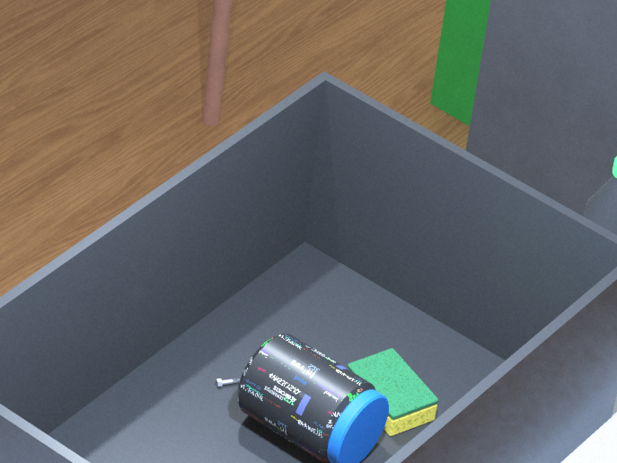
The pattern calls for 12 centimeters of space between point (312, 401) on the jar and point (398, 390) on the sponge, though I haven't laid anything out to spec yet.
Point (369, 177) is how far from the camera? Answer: 320 centimeters
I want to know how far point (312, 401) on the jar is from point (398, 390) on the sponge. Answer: 13 centimeters
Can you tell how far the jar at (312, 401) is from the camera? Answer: 301 centimeters
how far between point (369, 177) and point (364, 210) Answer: 5 centimeters
